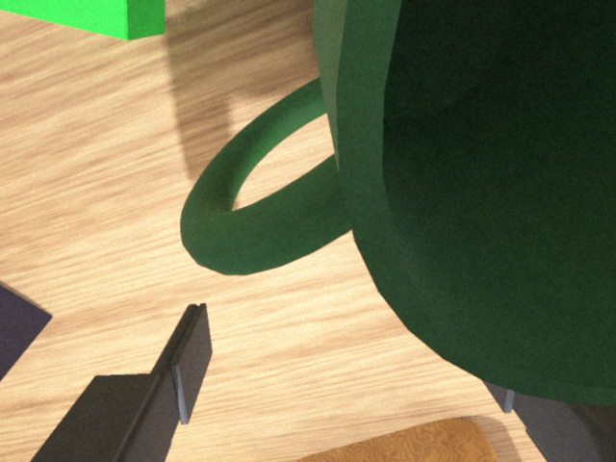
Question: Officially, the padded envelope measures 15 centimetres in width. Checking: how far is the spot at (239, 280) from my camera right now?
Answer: 17.5 centimetres

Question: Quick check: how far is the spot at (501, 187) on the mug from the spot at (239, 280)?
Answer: 12.7 centimetres

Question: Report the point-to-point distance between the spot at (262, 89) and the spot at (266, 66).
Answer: 0.7 centimetres

